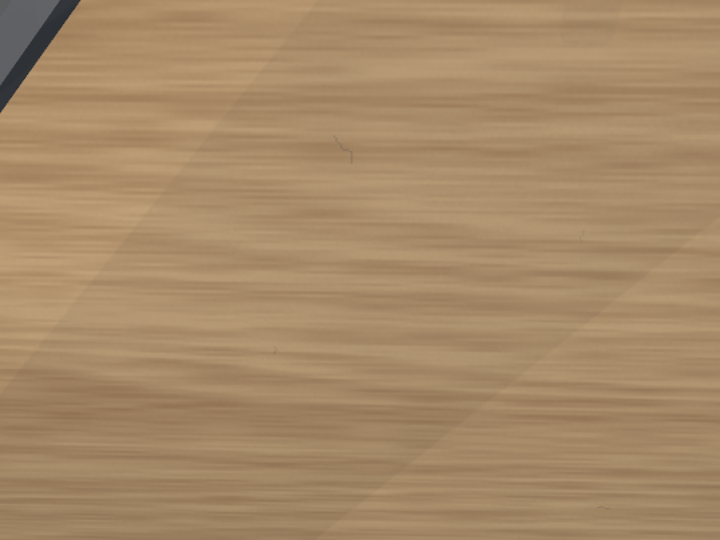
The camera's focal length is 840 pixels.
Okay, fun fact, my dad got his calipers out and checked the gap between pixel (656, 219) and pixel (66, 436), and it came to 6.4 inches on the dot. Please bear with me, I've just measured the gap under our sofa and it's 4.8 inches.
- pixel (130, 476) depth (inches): 9.3
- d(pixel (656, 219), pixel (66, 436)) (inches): 6.4
